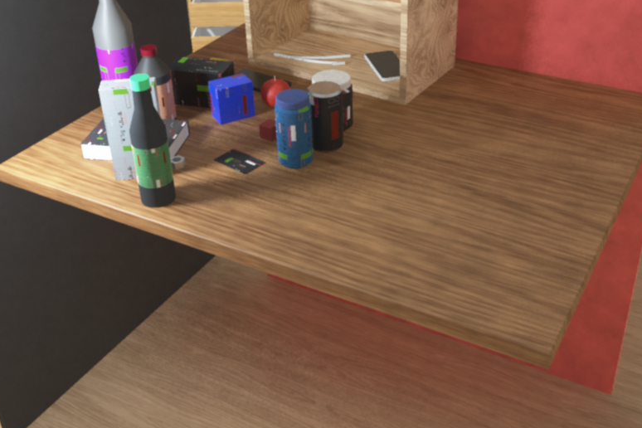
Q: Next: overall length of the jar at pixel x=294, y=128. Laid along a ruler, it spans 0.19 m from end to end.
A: 0.19 m
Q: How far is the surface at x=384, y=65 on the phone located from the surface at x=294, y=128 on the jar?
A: about 0.6 m
